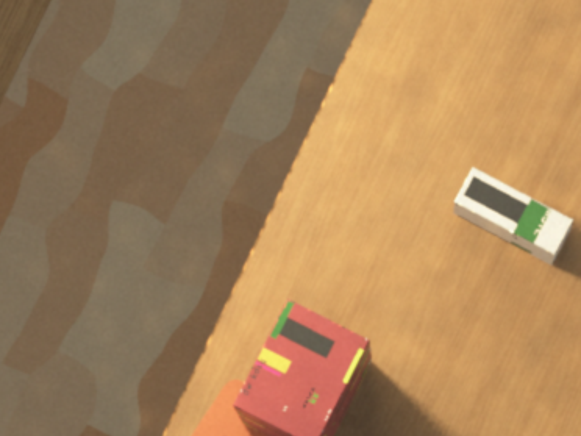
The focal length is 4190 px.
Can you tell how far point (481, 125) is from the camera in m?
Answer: 3.11 metres
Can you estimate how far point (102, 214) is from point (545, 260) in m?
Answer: 0.85 metres
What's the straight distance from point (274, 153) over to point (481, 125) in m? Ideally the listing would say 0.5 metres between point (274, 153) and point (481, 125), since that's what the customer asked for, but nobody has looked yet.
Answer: 0.76 metres
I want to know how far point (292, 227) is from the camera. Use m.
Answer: 3.1 metres
